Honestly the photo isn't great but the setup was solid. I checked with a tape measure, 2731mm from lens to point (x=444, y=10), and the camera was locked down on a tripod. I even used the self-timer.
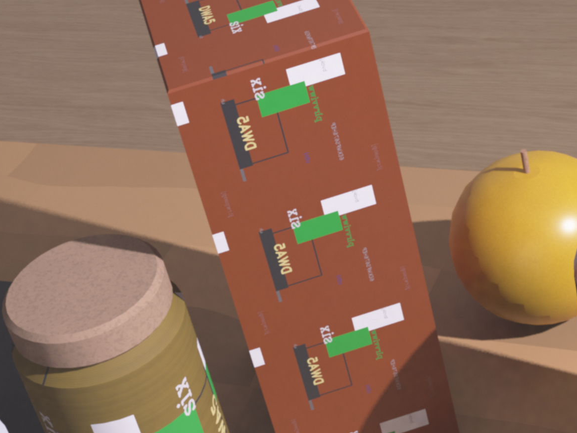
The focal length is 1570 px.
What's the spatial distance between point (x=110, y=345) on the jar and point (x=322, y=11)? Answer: Roughly 132mm
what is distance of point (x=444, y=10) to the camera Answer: 2731mm
